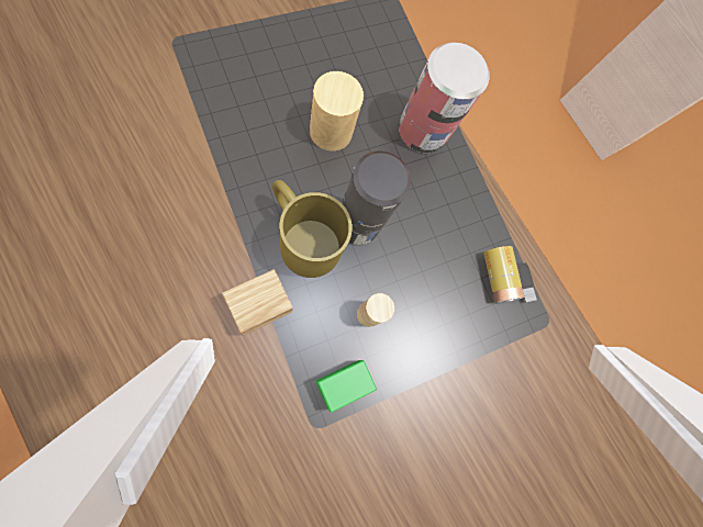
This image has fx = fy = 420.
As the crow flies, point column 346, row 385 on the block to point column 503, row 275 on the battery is 218 mm.
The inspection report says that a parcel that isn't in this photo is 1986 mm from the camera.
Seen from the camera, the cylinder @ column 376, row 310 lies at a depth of 423 mm.
